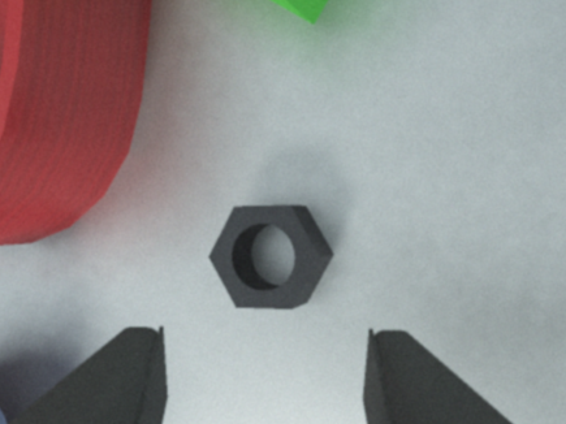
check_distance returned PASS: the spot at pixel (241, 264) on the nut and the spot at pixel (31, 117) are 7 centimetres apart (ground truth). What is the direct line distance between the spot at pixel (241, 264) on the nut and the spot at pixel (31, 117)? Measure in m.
0.07

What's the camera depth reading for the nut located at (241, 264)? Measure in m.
0.202

